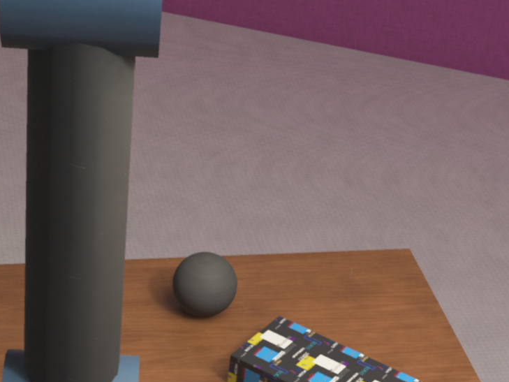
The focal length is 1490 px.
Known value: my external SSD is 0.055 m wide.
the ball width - 0.07 m
